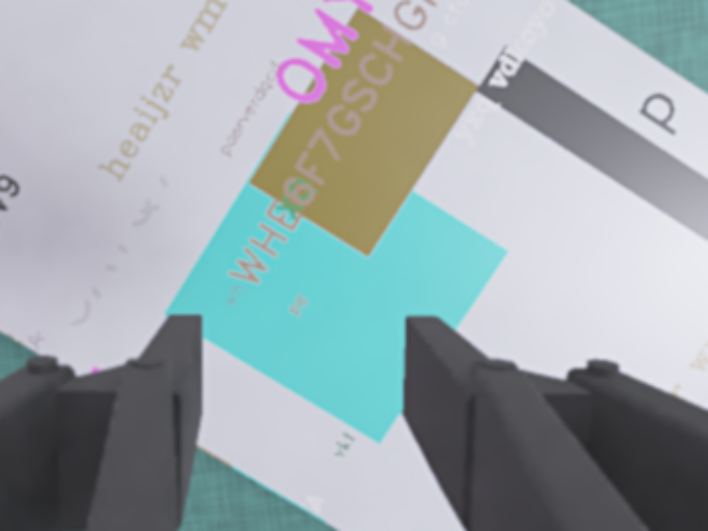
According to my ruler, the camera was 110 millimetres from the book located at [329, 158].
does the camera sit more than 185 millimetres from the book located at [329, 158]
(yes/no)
No
